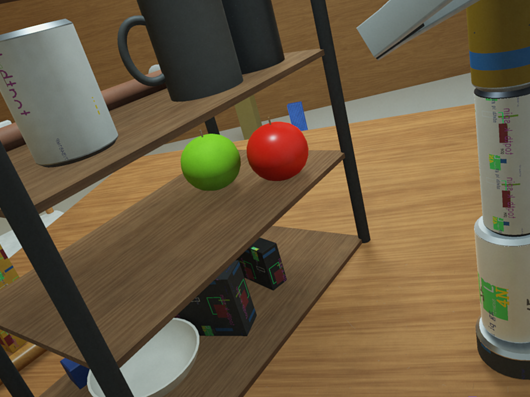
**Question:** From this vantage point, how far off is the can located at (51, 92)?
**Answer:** Depth: 386mm.

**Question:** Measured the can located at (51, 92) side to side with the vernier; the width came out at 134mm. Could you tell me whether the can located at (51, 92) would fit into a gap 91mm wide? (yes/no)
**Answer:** No.

